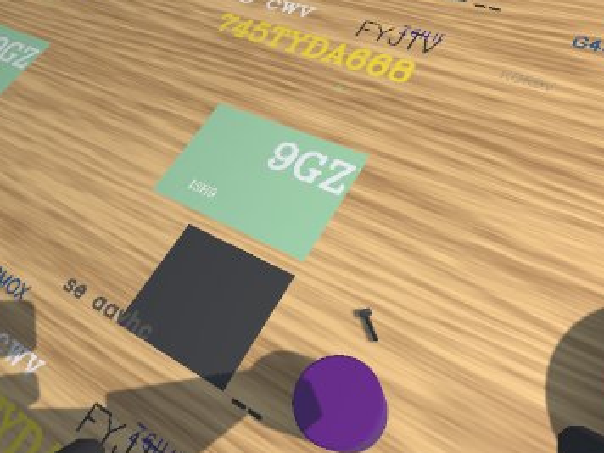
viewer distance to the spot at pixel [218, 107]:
37cm.
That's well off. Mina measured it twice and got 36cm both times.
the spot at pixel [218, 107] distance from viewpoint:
36cm.
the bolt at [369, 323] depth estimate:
25cm.
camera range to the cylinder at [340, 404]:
19cm.
